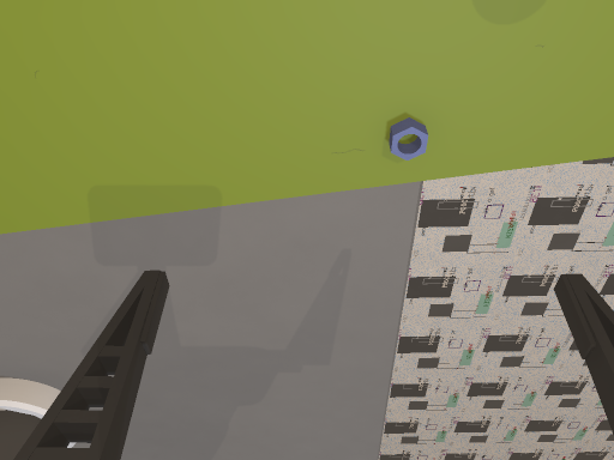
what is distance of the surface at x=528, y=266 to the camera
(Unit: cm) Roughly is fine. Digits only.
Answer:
163
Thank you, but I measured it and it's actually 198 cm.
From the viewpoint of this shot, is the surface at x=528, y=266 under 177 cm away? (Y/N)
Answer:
N
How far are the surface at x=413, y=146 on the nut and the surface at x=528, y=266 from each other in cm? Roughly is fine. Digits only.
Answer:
186
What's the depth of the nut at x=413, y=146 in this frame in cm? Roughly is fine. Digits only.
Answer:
30
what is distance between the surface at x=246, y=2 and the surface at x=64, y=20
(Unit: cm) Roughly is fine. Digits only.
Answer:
9
